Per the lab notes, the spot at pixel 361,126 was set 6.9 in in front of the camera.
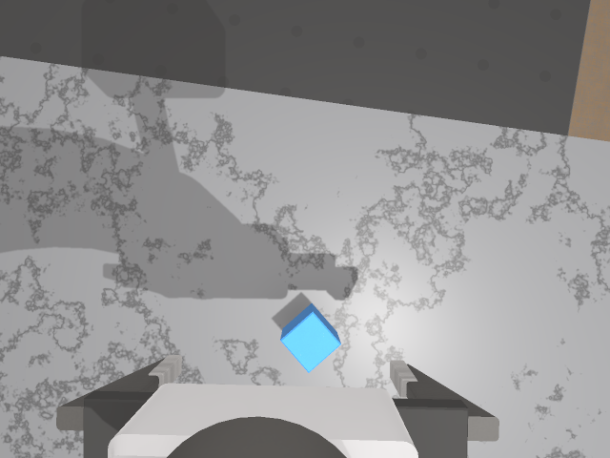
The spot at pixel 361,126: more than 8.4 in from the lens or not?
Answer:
No
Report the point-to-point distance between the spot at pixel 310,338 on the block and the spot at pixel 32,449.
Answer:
6.3 in
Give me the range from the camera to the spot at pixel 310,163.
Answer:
6.9 in
